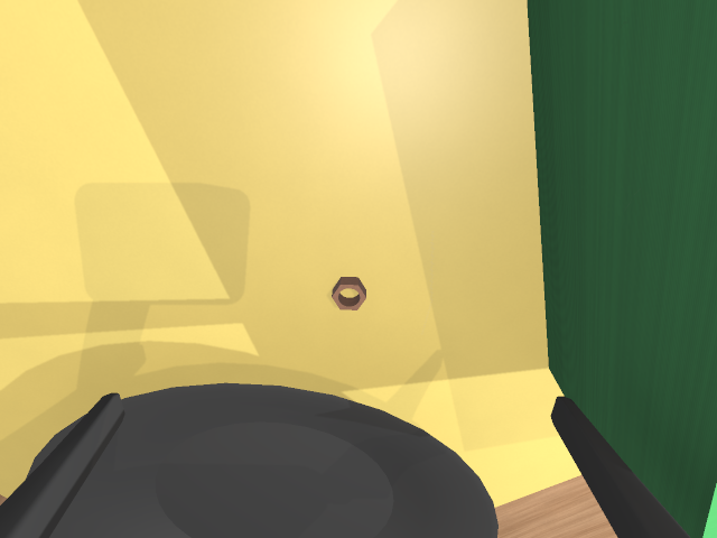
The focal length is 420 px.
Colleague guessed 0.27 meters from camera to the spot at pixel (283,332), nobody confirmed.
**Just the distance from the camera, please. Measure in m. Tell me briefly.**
Estimated at 0.15 meters.

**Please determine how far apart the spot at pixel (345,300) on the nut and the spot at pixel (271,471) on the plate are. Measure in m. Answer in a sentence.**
I'd say 0.09 meters.

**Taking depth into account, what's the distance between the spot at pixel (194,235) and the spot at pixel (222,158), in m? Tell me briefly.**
About 0.03 meters, straight-line.

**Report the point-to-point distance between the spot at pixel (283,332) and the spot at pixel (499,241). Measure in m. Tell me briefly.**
Straight line: 0.08 meters.

